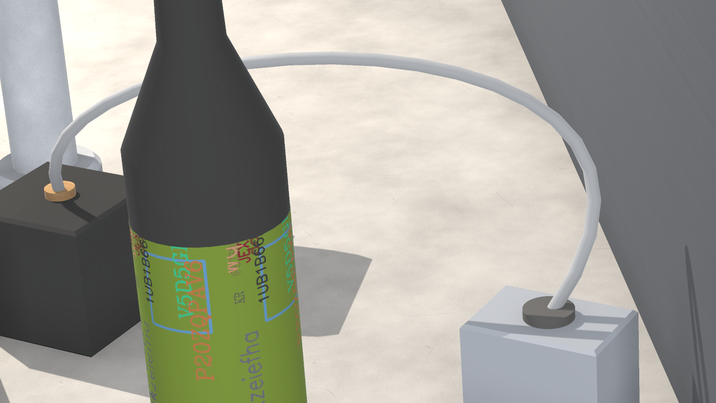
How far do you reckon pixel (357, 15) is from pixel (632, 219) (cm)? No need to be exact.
About 55 centimetres
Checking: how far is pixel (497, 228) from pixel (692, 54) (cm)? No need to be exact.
About 34 centimetres
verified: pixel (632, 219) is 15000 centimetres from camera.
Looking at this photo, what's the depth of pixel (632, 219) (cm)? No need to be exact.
15000 centimetres can't be right. It looks like about 121 centimetres.
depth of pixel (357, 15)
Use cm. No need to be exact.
About 171 centimetres
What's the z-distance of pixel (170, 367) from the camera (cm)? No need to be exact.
About 101 centimetres
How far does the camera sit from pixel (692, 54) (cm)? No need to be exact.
About 101 centimetres
